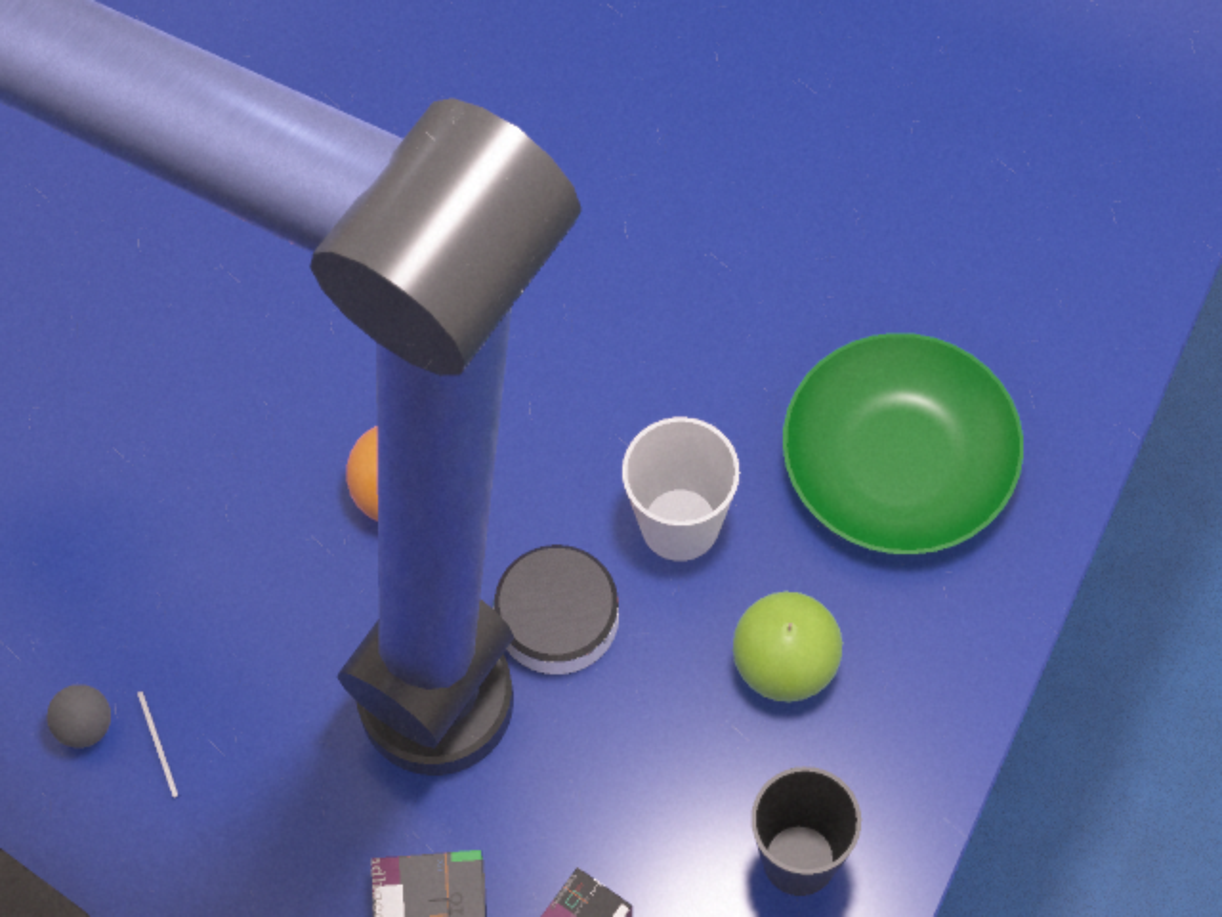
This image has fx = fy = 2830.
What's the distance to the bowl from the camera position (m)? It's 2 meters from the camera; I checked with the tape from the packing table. 2
